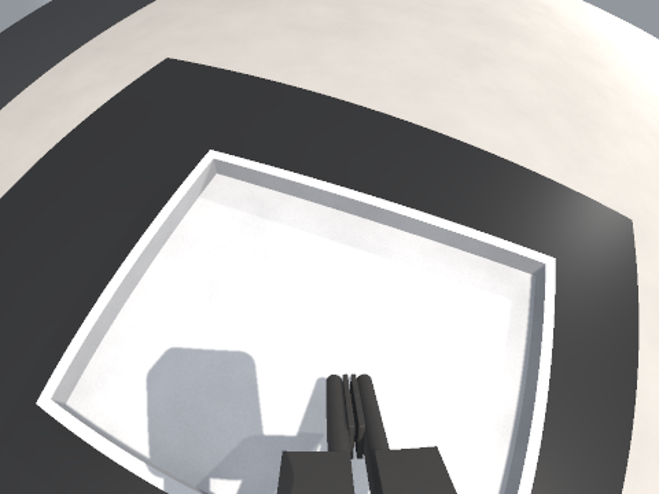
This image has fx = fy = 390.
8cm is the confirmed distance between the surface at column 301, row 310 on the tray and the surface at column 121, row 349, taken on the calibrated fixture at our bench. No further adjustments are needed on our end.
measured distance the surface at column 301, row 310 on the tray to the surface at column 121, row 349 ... 8cm.
